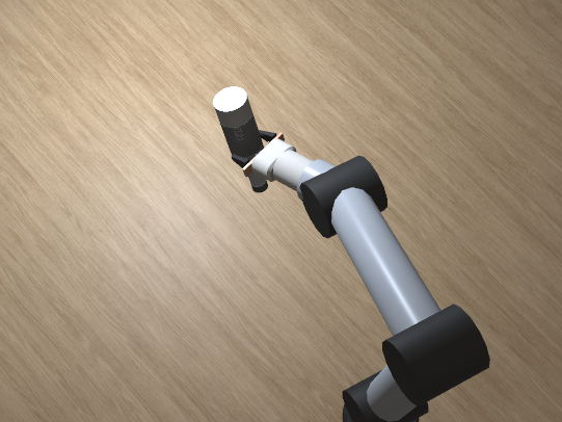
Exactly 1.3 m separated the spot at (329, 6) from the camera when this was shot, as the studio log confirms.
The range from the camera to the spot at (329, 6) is 1.3 m.
